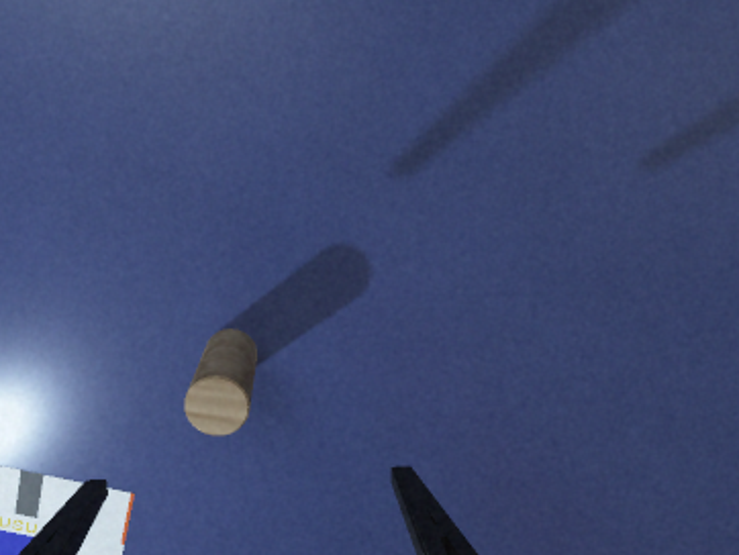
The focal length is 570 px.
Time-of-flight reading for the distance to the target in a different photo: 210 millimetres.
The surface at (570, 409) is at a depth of 244 millimetres.
